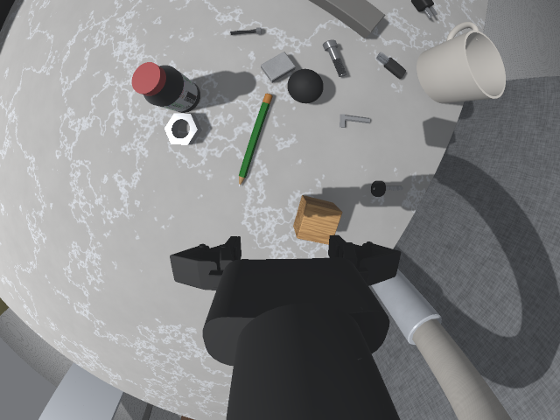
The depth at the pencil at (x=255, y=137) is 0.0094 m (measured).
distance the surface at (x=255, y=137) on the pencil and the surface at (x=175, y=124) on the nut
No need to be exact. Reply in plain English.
That's roughly 0.1 m.

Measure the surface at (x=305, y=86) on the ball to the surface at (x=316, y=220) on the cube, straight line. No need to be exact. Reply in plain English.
About 0.15 m apart.

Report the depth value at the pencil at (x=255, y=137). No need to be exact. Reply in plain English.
That 0.0094 m doesn't fit this picture. I'd estimate 0.27 m.

